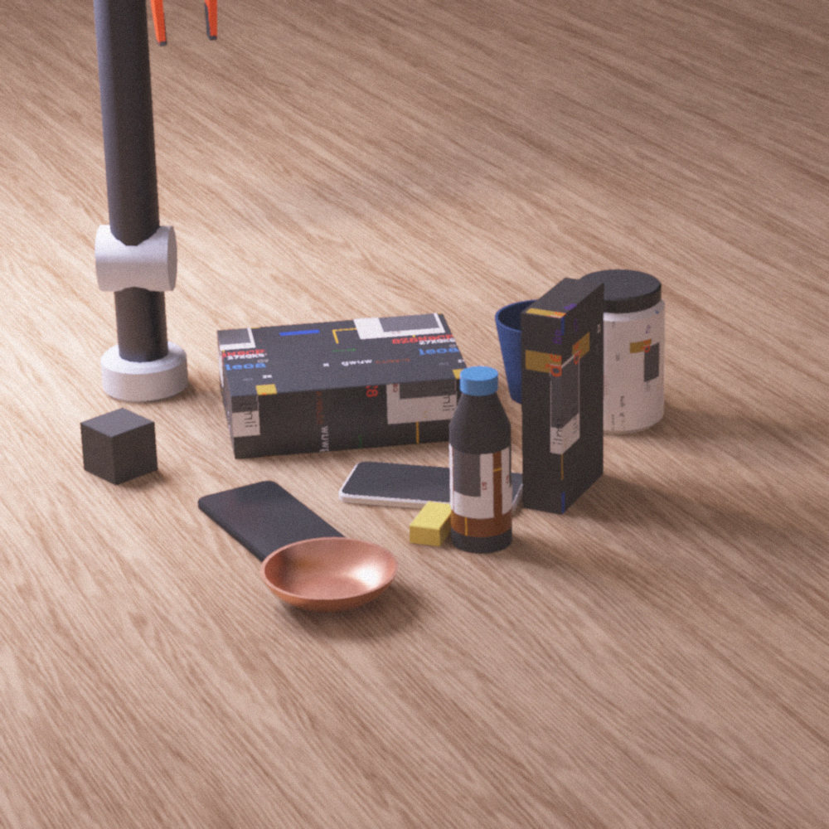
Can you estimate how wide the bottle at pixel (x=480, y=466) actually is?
0.05 m
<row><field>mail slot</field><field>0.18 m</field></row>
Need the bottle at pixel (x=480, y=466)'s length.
0.15 m
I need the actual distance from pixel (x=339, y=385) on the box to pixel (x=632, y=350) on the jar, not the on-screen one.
0.26 m
